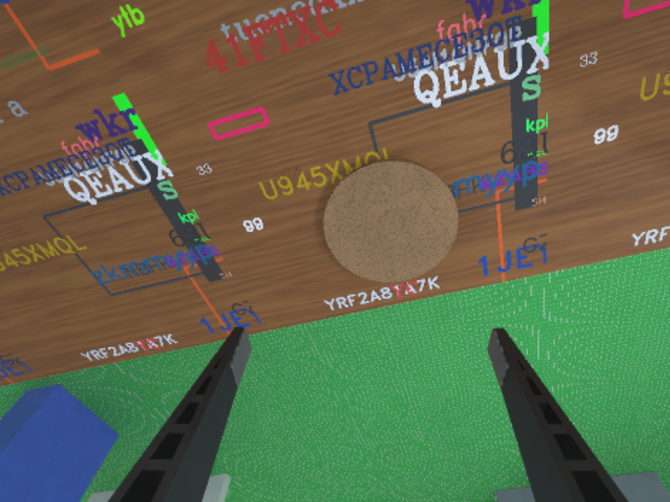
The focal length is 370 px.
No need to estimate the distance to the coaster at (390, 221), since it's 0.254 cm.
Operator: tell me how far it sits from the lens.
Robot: About 0.254 m, going by the photo. Is 0.254 cm a typo?
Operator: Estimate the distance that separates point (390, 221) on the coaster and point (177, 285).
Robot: 0.176 m
